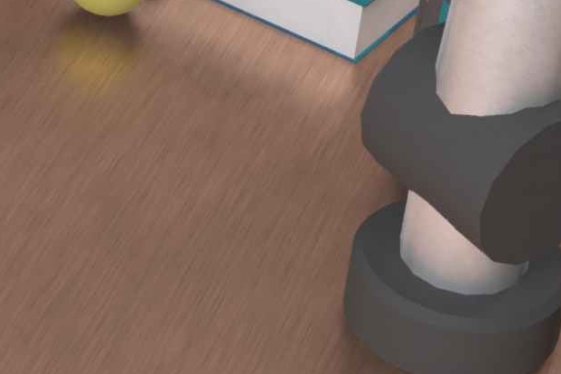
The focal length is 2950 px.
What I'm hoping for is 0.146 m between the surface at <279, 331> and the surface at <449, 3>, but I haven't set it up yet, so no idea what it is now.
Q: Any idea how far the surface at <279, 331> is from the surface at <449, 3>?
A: approximately 0.163 m
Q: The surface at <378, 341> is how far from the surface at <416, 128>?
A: approximately 0.095 m
